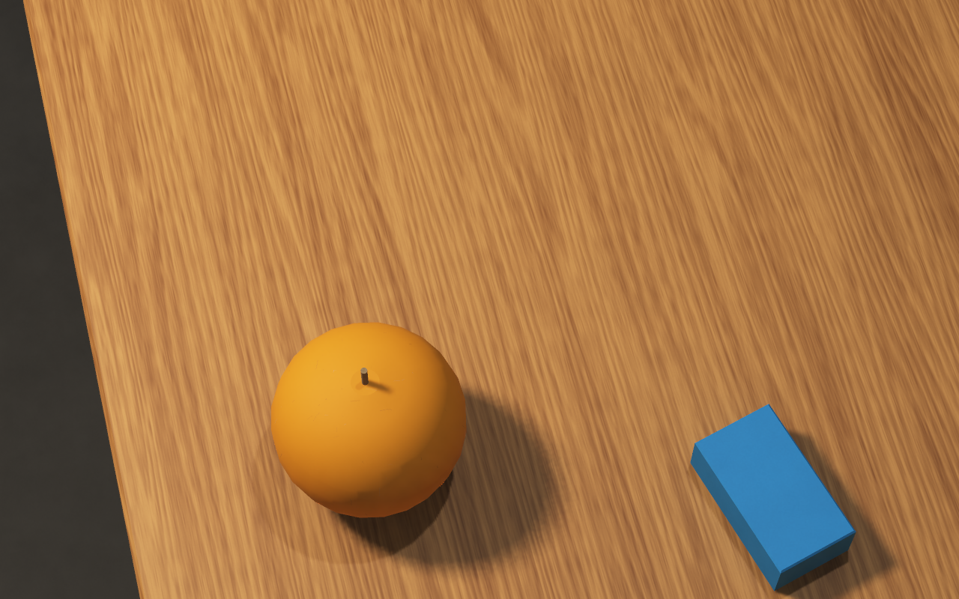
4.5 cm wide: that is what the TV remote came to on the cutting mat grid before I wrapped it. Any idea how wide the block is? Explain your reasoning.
Distance from the camera ~ 85.2 cm
Opposite edges: (730, 523), (813, 469)
Size in the image = sqrt((813 - 730)**2 + (523 - 469)**2) = 99 px
Focal length ~ 2200 px
Physical size = distance from the camera * size in the image / focal length = 85.2 * 99 / 2200 = 3.8 cm
